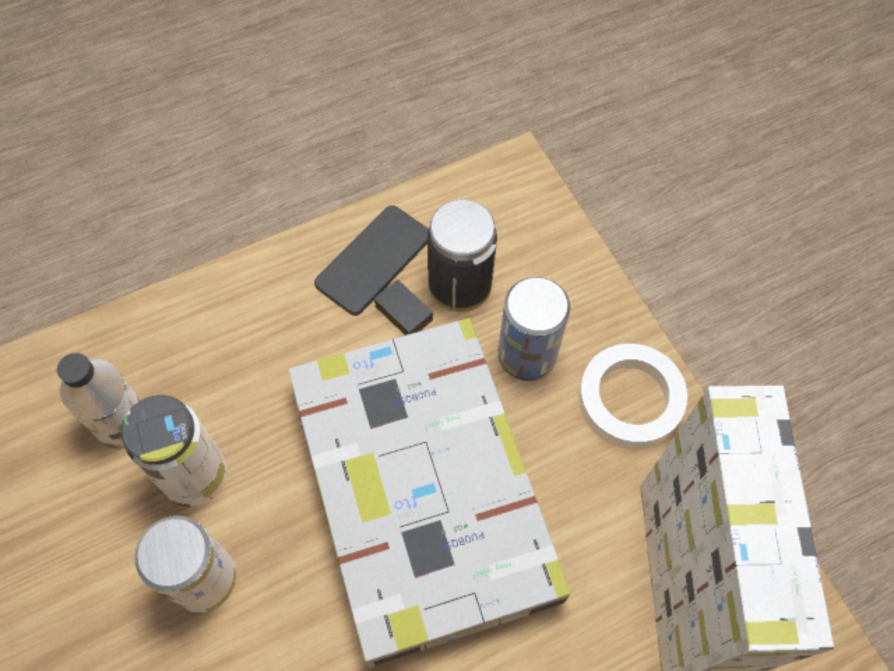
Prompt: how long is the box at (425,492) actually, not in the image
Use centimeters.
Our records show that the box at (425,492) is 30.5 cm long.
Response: 30.5

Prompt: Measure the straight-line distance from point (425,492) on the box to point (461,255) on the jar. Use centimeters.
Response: 24

